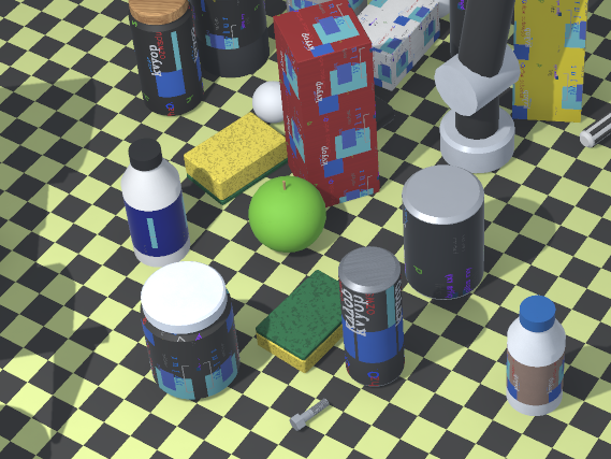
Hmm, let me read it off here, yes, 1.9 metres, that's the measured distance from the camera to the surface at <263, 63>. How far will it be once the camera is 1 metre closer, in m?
0.9 metres
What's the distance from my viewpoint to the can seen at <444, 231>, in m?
1.59 metres
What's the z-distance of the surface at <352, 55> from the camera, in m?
1.63 metres
